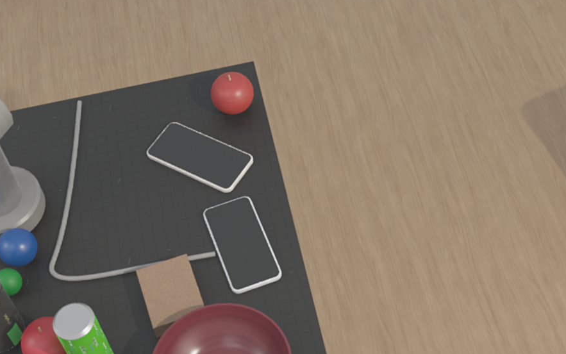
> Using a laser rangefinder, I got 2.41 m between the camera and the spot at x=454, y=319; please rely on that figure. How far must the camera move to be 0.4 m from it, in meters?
2.01 m
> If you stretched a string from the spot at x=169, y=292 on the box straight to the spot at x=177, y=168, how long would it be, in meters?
0.24 m
